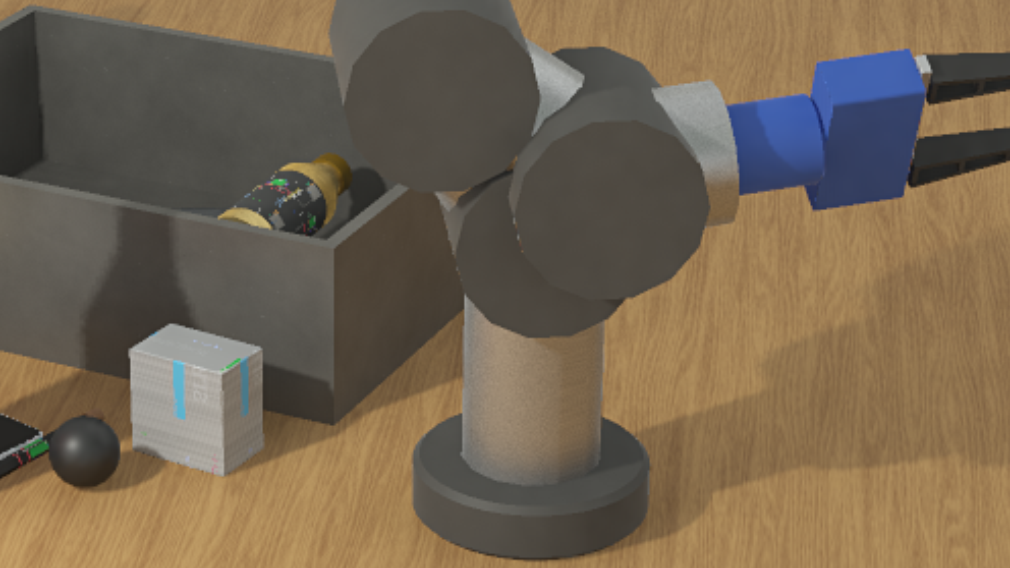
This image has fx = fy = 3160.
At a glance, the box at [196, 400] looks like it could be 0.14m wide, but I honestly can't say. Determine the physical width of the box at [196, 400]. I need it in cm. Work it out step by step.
Depth ≈ 191.0 cm
Edge pixels: (131, 400), (261, 400)
Span in the image = 261 - 131 = 130 px
Physical span = depth * span in the image / focal length = 191.0 * 130 / 3160 = 7.9 cm
